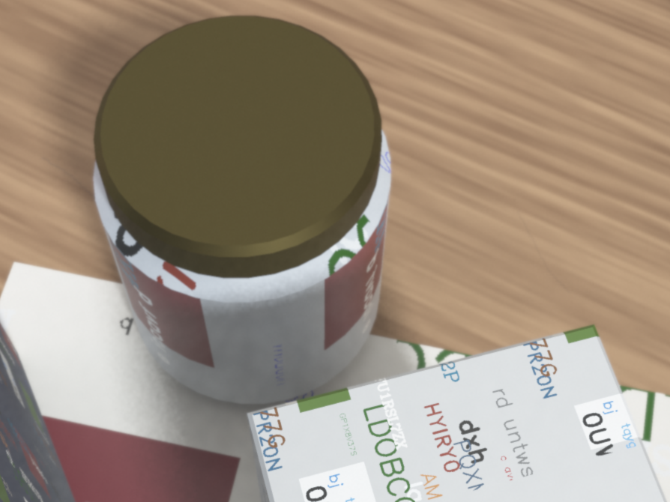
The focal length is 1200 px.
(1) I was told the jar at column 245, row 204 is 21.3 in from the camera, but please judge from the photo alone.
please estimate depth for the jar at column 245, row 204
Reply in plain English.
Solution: Around 11.1 in.
